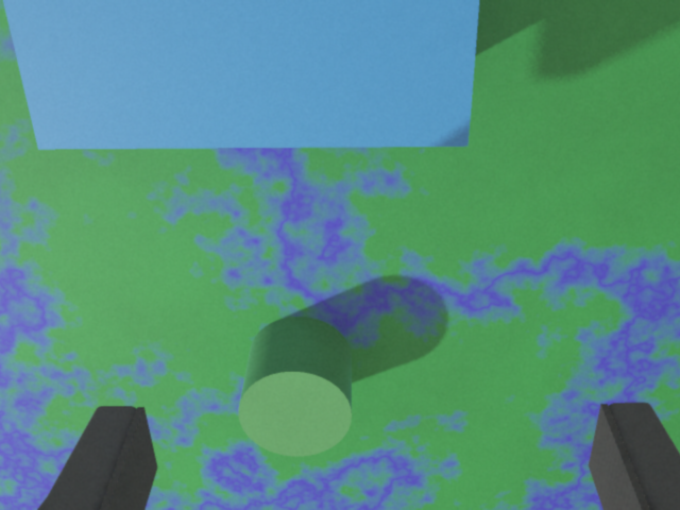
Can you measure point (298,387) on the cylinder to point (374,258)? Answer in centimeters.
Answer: 4.2 cm
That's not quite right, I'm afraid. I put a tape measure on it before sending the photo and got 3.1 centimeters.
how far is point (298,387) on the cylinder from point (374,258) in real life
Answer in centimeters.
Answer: 3.1 cm
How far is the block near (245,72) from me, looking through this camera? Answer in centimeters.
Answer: 10.3 cm
